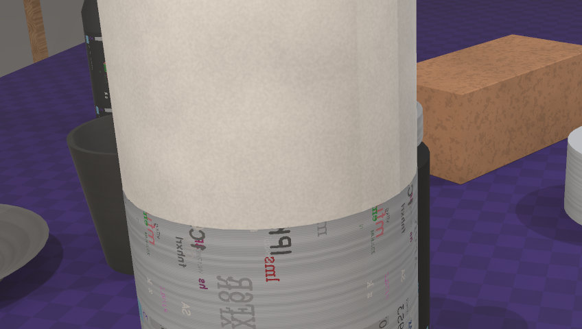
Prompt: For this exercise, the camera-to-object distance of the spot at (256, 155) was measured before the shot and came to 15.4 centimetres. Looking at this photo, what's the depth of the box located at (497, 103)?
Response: About 46.2 centimetres.

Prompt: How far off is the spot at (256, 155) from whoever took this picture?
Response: 15.4 centimetres.

